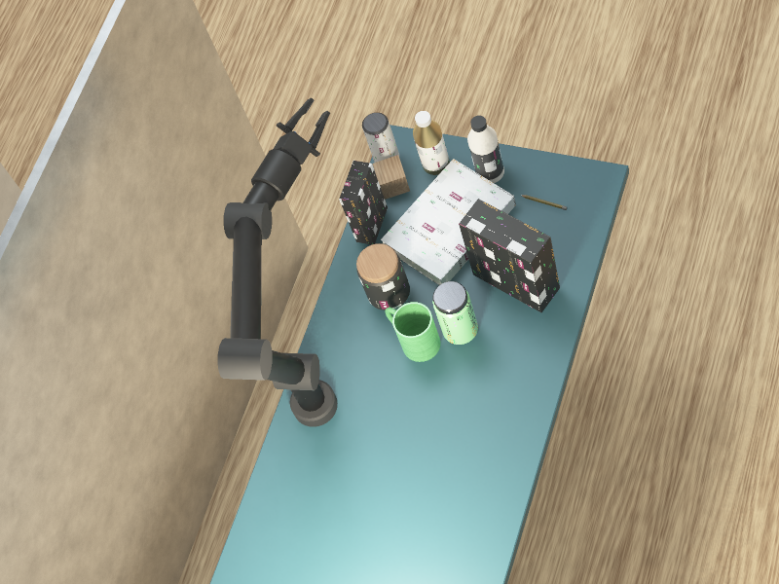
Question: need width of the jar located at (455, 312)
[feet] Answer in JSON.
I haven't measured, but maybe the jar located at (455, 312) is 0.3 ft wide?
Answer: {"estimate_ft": 0.2}

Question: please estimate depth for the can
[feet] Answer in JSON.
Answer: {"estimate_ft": 9.8}

